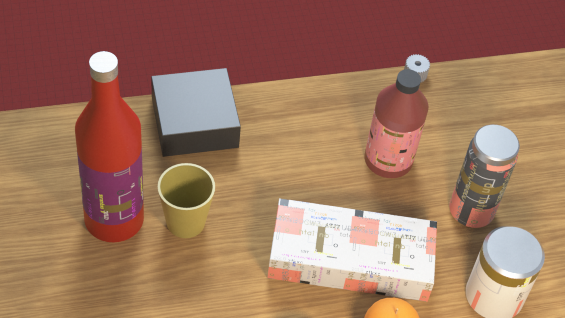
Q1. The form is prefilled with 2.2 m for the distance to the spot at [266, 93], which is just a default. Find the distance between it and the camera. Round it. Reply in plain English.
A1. The depth of the spot at [266, 93] is 1.6 m.

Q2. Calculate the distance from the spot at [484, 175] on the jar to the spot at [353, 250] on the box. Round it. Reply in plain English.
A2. A straight line from the spot at [484, 175] on the jar to the spot at [353, 250] on the box would be 0.2 m long.

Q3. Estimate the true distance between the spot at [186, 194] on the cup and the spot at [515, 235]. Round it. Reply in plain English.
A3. The Euclidean distance from the spot at [186, 194] on the cup to the spot at [515, 235] measures 0.4 m.

